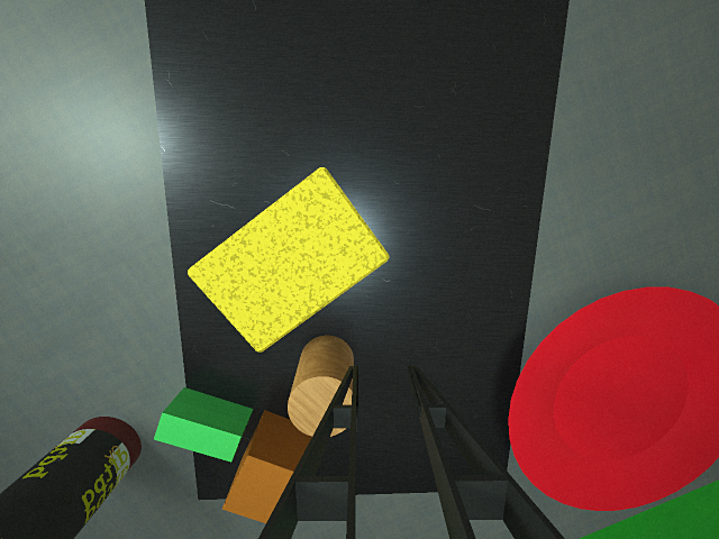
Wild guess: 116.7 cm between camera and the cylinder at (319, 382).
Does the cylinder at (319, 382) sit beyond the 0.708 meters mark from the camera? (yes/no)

no

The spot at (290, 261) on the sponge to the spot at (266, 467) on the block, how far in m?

roughly 0.148 meters

